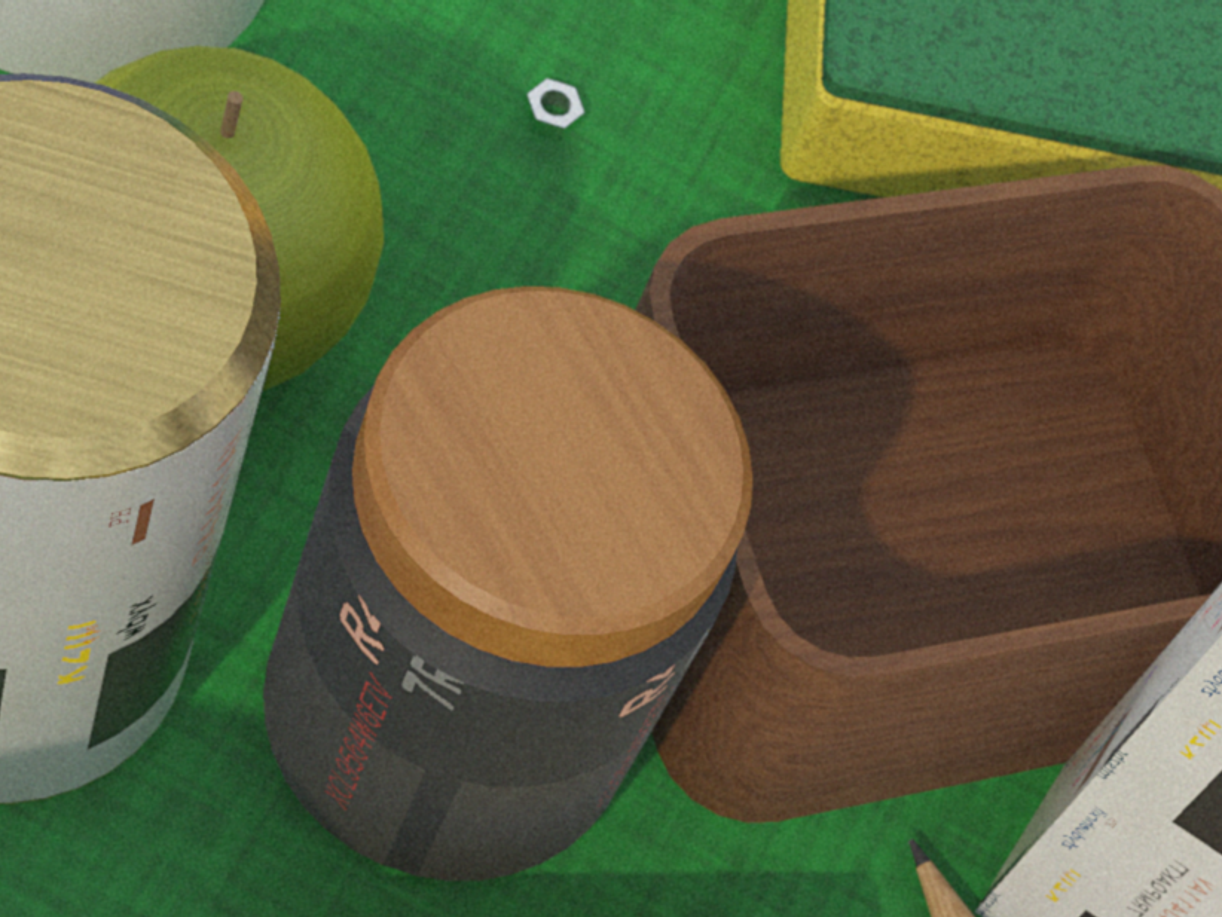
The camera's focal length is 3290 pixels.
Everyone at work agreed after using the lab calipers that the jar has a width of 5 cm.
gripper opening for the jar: 5 cm.
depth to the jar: 38.6 cm.
